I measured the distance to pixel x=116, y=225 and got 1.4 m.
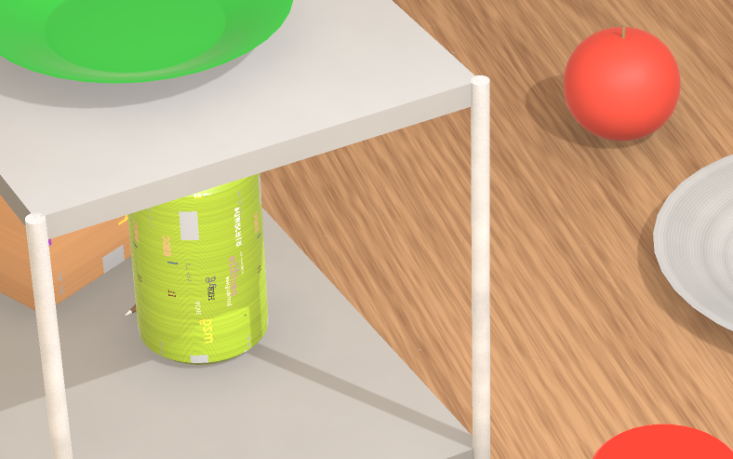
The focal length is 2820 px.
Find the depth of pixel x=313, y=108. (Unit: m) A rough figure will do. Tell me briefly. The depth is 1.2 m.
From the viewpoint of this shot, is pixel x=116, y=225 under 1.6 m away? yes
